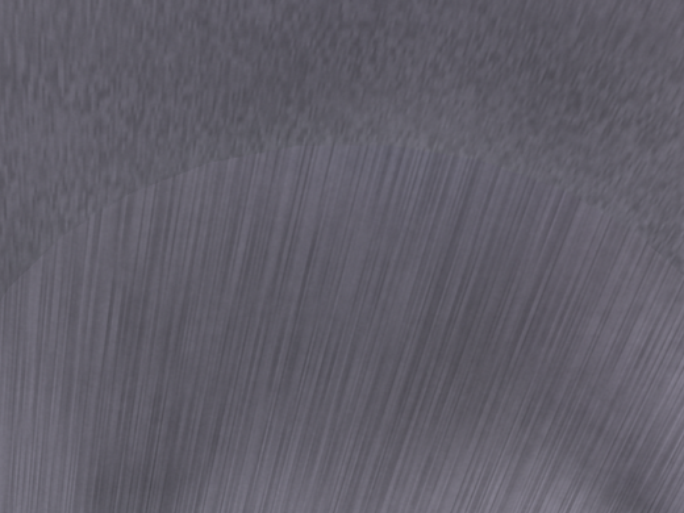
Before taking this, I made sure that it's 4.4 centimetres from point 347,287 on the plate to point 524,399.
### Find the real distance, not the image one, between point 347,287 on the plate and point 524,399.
Straight line: 4.4 centimetres.

